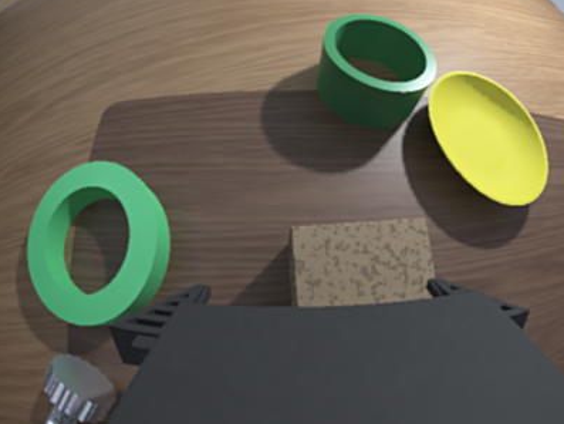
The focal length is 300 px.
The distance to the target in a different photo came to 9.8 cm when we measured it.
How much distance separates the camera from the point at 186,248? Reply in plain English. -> It's 19.4 cm away.
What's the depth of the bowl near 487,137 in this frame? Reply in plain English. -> That's 22.4 cm.
